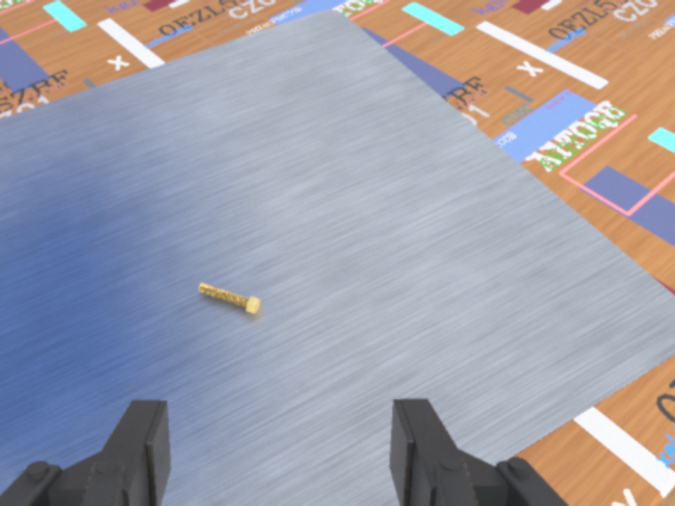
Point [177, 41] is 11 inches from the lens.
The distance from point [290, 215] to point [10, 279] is 4 inches.
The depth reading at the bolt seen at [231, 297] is 7 inches.
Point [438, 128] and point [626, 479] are 5 inches apart.
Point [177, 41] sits 11 inches from the camera.
